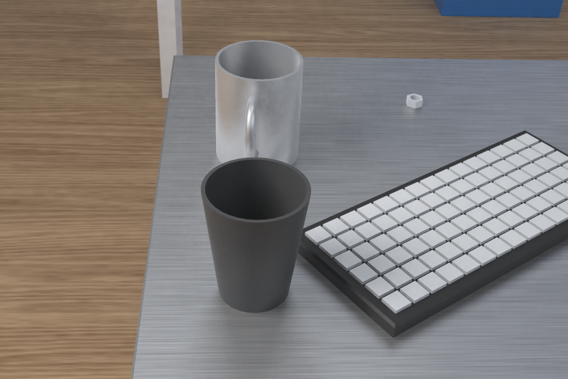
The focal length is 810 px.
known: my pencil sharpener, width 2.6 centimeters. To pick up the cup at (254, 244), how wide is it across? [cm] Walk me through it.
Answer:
Distance from the camera ≈ 58.6 cm
Edge pixels: (207, 223), (299, 244)
Apparent size = sqrt((299 - 207)^2 + (244 - 223)^2) = 94 px
Real size = distance from the camera * apparent size / focal length = 58.6 * 94 / 810 = 6.8 cm
